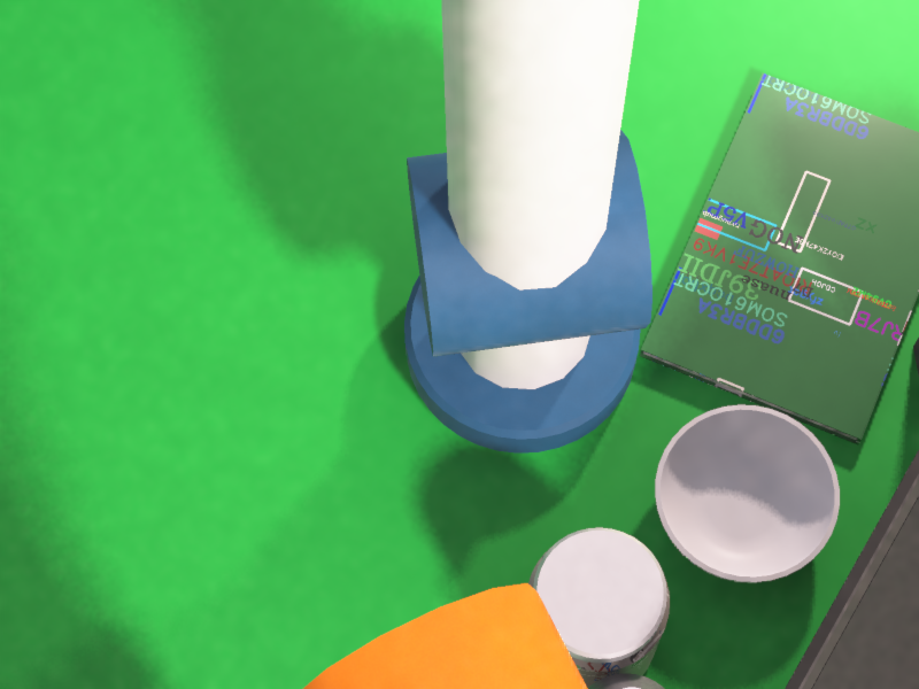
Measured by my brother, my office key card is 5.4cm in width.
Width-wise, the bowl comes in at 10.6cm.
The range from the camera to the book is 120cm.
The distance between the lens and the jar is 102.7cm.
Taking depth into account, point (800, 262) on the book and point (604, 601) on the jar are 28.6cm apart.
